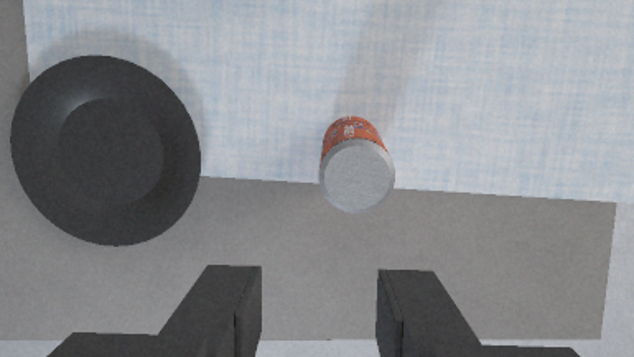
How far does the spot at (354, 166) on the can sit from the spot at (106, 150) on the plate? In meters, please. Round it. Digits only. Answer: 0.27
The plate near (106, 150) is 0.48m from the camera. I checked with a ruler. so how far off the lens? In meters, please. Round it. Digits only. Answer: 0.48
